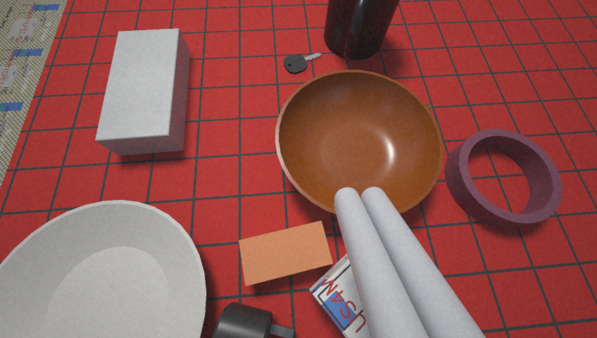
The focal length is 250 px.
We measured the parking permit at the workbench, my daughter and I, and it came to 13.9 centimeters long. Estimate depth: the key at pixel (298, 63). ~29.4 centimeters.
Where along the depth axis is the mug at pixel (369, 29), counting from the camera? ~26.3 centimeters.
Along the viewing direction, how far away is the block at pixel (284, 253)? ~19.9 centimeters.
